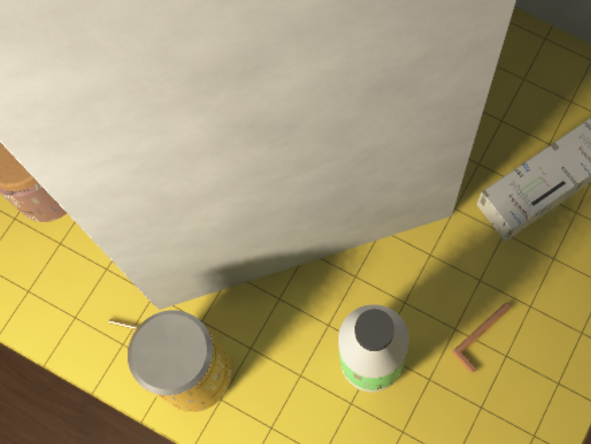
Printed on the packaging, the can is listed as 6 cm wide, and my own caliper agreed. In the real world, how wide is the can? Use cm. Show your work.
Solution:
True size = 6.0 cm (your figure)
There's nothing to calculate: the width is 6.0 cm.
